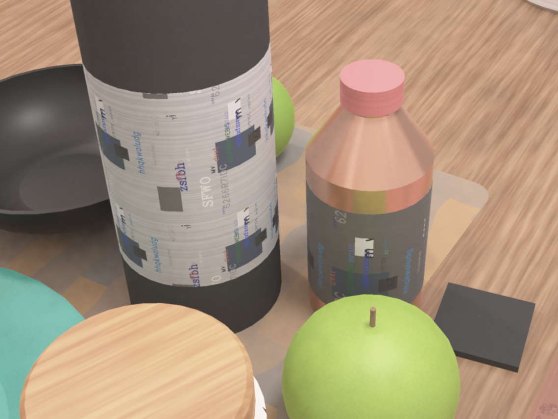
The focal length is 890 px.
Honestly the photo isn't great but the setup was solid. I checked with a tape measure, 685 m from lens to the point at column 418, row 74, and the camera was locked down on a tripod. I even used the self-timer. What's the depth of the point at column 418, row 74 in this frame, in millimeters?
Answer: That 685 m doesn't fit this picture. I'd estimate 685 millimeters.
